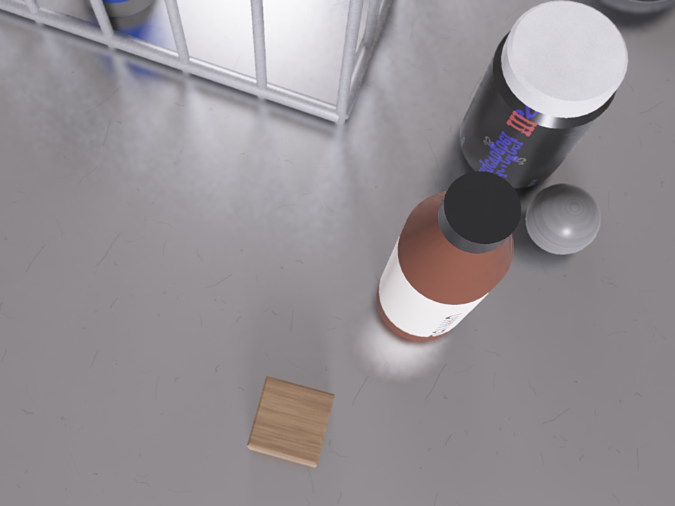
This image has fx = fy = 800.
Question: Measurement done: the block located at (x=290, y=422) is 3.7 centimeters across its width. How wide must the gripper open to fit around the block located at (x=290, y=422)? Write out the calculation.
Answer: Real size = 3.7 cm (your figure)
There's nothing to calculate: the width is 3.7 cm.
